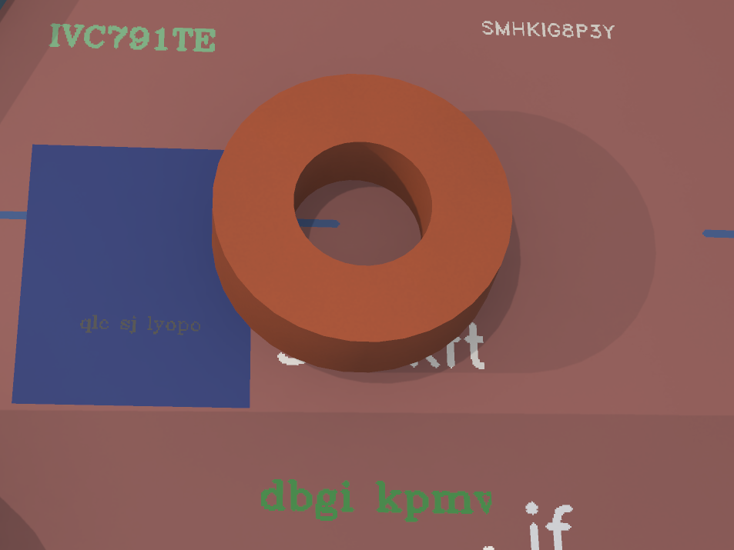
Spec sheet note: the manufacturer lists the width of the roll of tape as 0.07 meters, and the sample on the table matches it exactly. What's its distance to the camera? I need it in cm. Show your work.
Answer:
Physical size ~ 7.0 cm, as given
Opposite edges: (212, 223), (511, 223)
Apparent size = 511 - 212 = 299 px
Focal length ~ 1500 px
Distance from the camera = focal length * physical size / apparent size = 1500 * 7.0 / 299 = 35.1 cm
